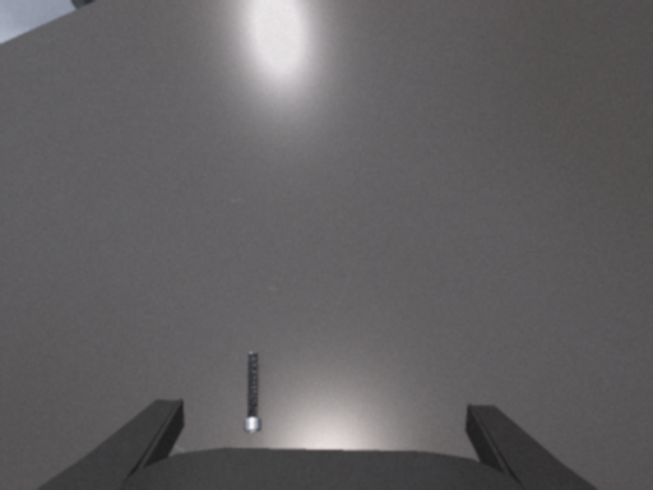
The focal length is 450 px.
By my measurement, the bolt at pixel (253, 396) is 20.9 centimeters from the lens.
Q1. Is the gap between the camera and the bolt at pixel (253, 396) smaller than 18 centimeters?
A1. nope

